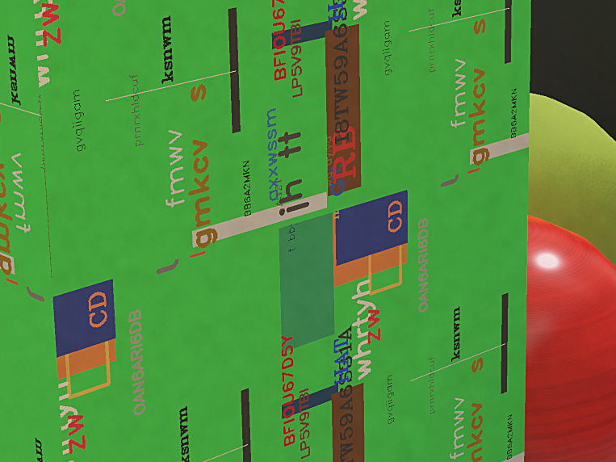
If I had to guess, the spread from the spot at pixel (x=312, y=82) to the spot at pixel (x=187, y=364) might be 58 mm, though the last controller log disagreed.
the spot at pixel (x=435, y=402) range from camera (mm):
301
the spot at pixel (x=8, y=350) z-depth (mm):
257
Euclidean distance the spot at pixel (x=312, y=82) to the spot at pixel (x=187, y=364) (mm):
42
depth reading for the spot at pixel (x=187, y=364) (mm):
264
